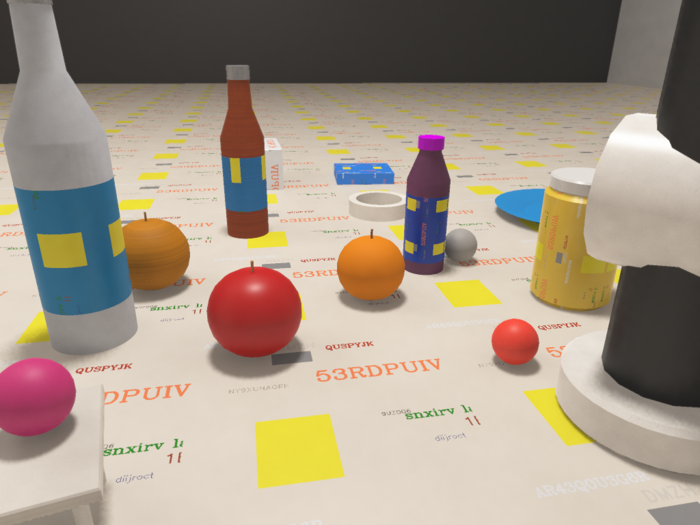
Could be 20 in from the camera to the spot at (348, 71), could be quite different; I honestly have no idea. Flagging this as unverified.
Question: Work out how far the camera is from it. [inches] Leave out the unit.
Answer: 147.1

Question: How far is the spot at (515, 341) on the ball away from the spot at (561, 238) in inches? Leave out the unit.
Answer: 5.9

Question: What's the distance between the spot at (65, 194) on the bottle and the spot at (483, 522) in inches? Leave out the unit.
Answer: 15.1

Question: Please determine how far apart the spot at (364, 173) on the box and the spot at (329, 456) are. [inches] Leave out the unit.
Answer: 29.7

